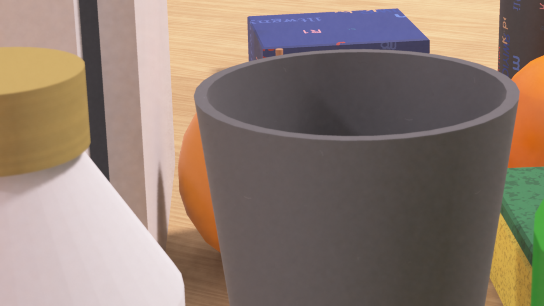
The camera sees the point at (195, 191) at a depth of 0.426 meters.
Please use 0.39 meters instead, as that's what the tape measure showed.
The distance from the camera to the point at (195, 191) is 0.39 meters.
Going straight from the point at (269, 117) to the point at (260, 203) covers 0.05 meters.
